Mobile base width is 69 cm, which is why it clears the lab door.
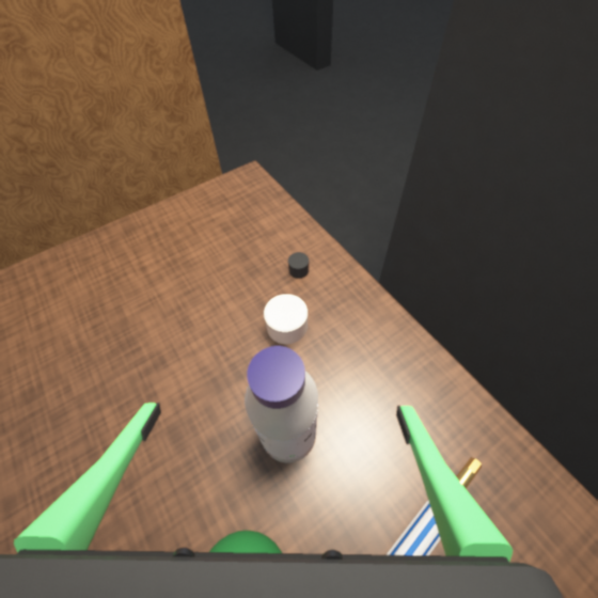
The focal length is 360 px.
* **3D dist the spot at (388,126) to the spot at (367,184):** 48.6 cm
